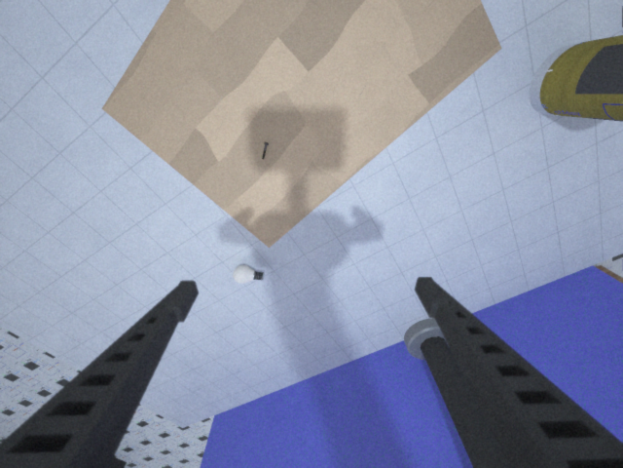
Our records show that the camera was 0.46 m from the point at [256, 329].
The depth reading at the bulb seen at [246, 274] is 0.372 m.
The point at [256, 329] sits 0.46 m from the camera.
